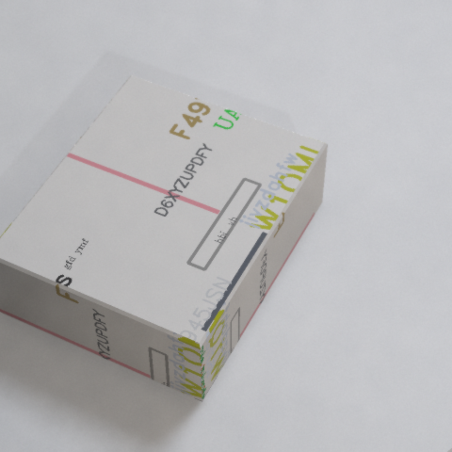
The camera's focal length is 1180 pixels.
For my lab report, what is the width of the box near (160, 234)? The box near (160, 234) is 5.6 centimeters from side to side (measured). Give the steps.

True size ≈ 5.6 cm, as given
Answer: 5.6 cm
